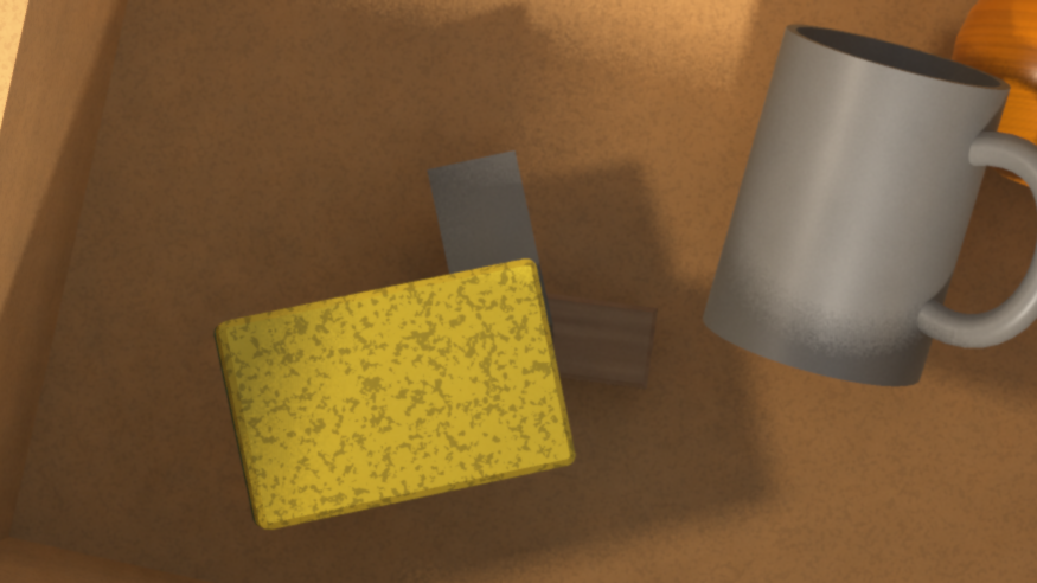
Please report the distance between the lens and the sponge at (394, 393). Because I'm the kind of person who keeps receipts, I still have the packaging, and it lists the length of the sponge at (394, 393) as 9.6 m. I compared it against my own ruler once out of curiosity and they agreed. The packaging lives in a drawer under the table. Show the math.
9.6 m can't be right, so I'll go by the picture.
Real size ≈ 9.6 cm
Opposite edges: (233, 428), (554, 360)
Size in pixels = √((554 - 233)² + (428 - 360)²) = 328 px
Focal length ≈ 2960 px
Distance from the camera = focal length · real size / size in pixels = 2960 · 9.6 / 328 = 86.6 cm
